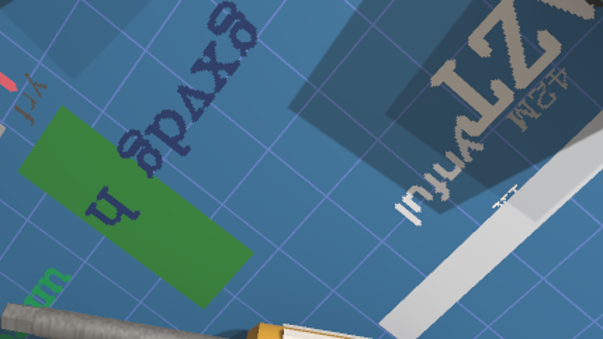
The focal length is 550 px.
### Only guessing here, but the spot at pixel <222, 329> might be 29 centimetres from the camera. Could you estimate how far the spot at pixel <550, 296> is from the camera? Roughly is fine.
16 centimetres

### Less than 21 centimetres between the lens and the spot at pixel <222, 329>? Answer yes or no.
yes

